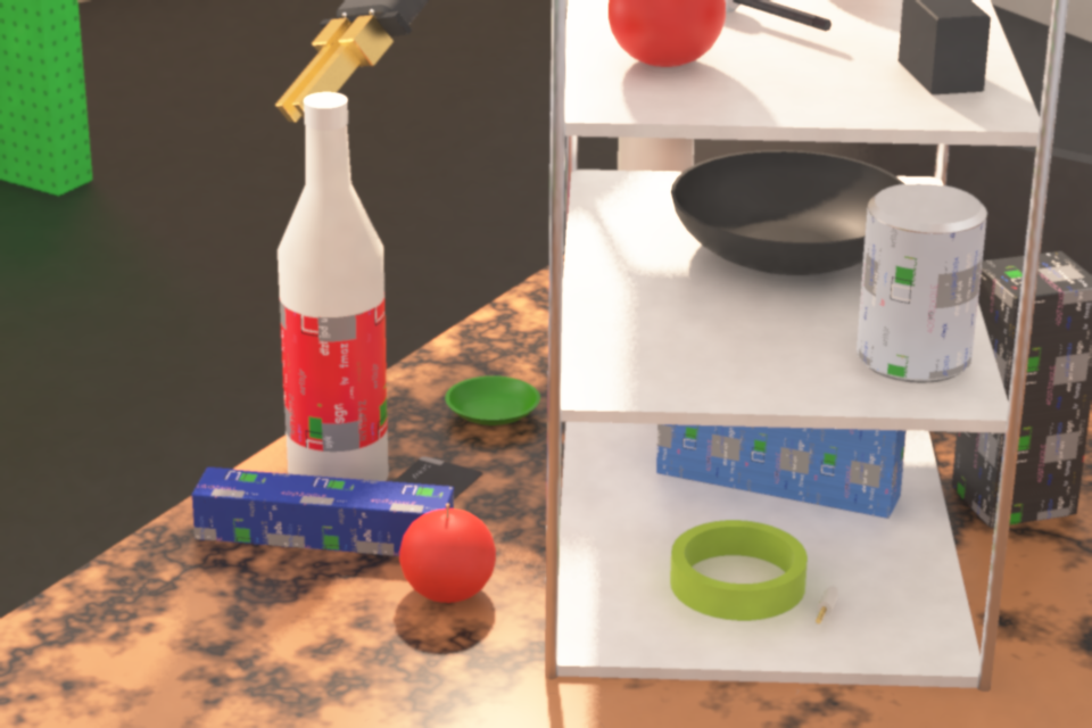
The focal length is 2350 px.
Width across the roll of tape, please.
The width of the roll of tape is 0.3ft.

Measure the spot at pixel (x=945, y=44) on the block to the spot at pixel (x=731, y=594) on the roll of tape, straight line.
Measured in 3D, the distance from the spot at pixel (x=945, y=44) on the block to the spot at pixel (x=731, y=594) on the roll of tape is 1.3ft.

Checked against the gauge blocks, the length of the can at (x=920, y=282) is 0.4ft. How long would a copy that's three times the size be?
That comes to 1.2ft.

